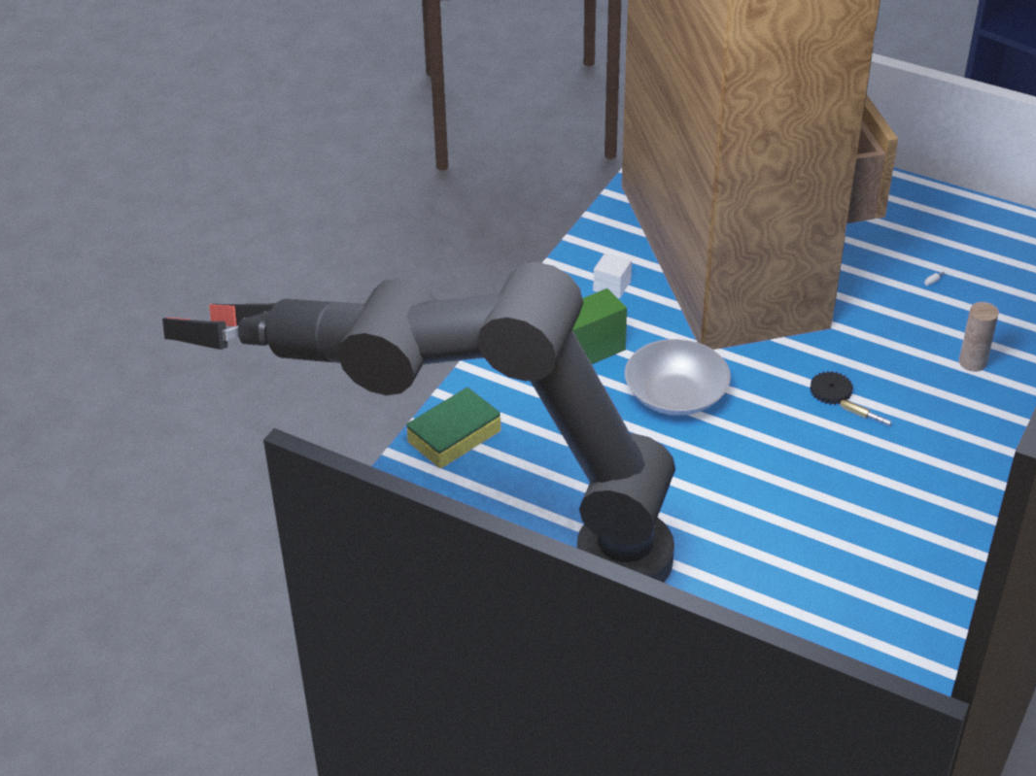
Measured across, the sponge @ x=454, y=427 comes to 0.07 m.
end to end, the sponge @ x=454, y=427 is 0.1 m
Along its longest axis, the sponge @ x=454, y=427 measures 0.1 m.
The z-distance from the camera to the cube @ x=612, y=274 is 2.14 m.
